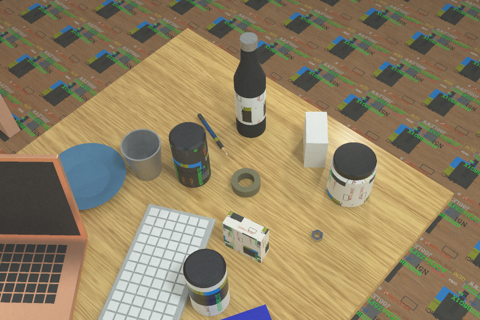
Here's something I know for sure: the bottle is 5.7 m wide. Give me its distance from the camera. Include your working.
5.7 m can't be right, so I'll go by the picture.
Actual span ≈ 5.7 cm
Edge pixels: (234, 84), (265, 84)
Span in pixels = 265 - 234 = 31 px
Focal length ≈ 570 px
Depth = focal length × actual span / span in pixels = 570 × 5.7 / 31 = 104.8 cm
